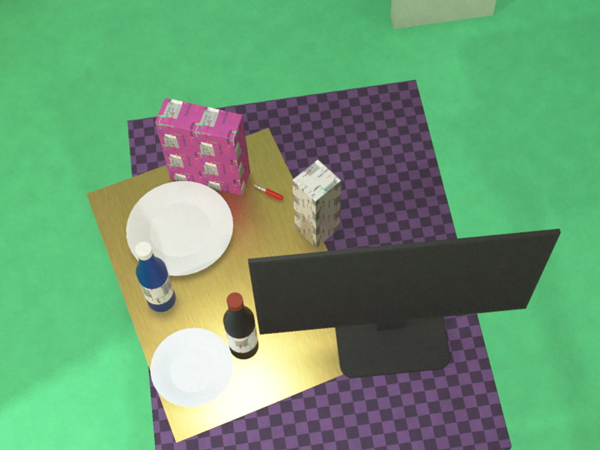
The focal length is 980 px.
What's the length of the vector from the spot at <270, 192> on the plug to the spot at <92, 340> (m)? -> about 0.84 m
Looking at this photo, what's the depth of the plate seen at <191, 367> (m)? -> about 1.95 m
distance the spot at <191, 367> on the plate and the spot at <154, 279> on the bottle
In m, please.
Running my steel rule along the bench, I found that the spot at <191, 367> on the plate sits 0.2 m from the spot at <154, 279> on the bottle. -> 0.2 m
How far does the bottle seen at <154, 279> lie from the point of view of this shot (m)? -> about 1.87 m
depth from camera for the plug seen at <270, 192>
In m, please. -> about 2.11 m
